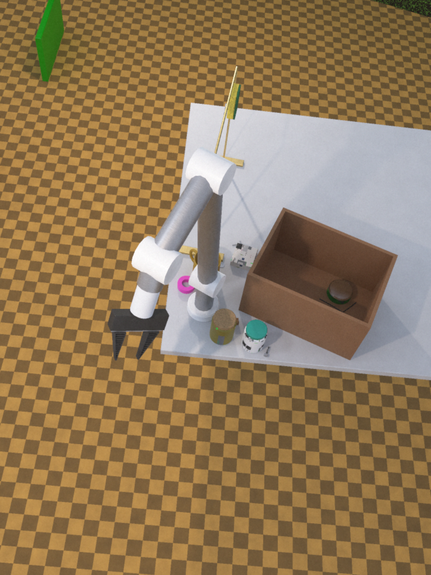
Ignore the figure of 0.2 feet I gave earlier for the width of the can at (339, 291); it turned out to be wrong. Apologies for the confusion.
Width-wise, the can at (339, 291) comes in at 0.3 feet.
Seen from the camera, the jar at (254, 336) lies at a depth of 6.2 feet.
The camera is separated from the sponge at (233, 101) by 6.6 feet.
